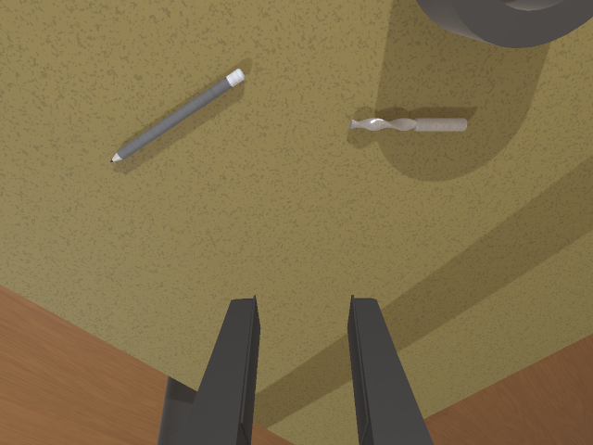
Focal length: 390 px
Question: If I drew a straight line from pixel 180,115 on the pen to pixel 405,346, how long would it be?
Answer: 331 millimetres

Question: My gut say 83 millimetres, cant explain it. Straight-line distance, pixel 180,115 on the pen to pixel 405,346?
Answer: 331 millimetres

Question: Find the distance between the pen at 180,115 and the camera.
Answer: 247 millimetres

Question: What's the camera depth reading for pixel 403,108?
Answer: 272 millimetres

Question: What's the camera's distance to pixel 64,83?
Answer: 234 millimetres

